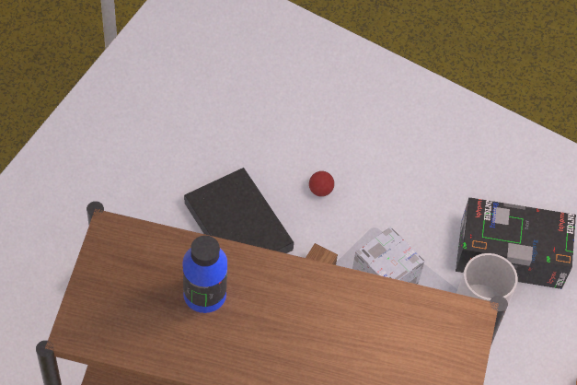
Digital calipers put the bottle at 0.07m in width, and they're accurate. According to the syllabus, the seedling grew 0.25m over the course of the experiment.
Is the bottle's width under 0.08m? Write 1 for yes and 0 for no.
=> 1
